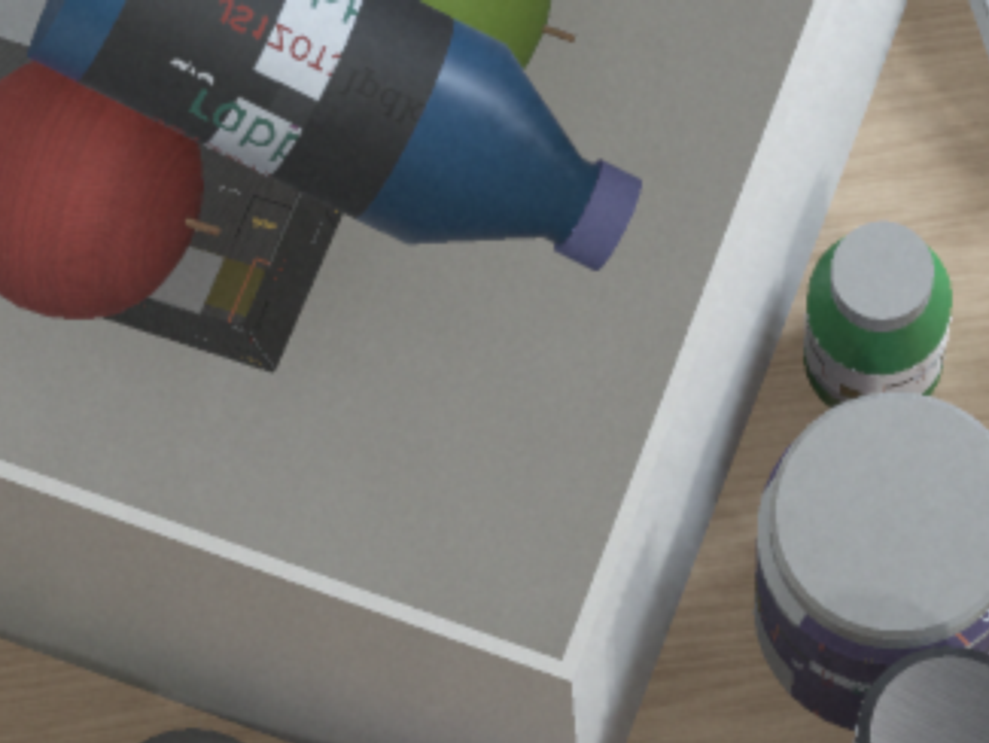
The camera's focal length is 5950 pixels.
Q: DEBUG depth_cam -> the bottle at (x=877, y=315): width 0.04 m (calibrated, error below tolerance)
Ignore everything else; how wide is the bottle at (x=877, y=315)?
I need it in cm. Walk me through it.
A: True size ≈ 4.0 cm (given)
Answer: 4.0 cm
